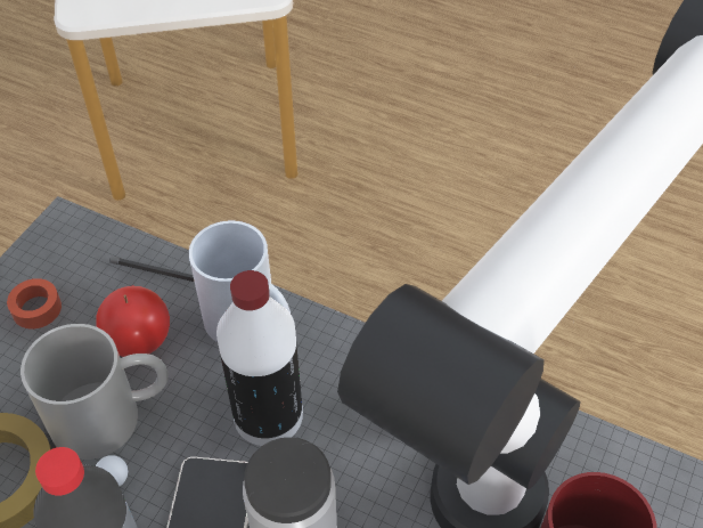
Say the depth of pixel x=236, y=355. 0.776 metres
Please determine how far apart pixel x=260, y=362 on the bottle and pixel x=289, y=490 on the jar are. 0.121 metres
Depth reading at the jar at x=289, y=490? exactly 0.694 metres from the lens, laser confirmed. 0.694 metres
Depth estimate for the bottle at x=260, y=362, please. 0.776 metres
